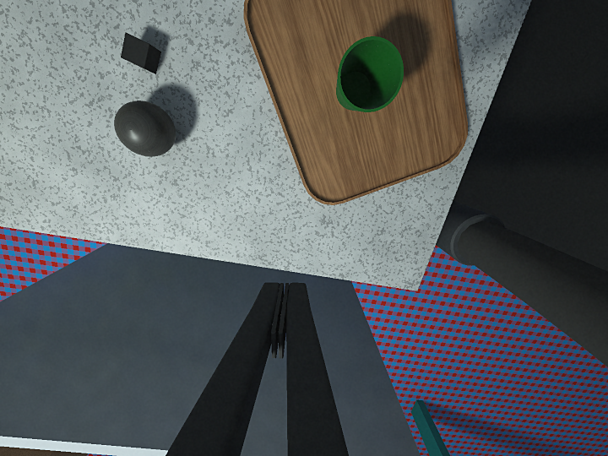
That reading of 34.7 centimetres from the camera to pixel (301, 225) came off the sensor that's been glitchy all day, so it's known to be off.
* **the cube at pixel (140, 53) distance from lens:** 29.8 centimetres
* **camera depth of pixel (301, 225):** 40.5 centimetres
